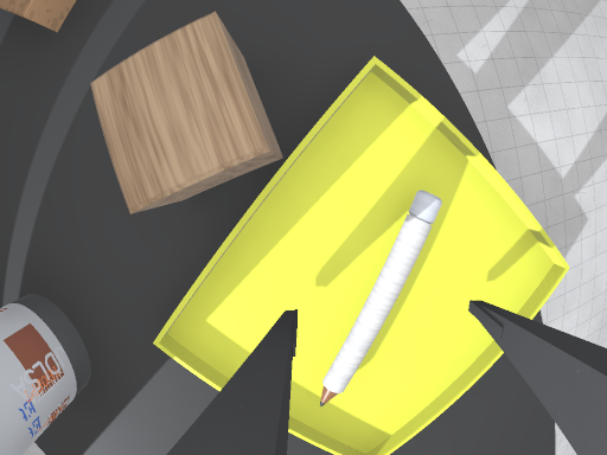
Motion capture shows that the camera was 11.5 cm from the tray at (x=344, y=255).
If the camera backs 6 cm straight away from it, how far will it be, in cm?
17.5 cm.

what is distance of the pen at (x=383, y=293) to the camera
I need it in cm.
10.7 cm.

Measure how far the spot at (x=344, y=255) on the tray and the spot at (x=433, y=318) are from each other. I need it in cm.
4.7 cm.

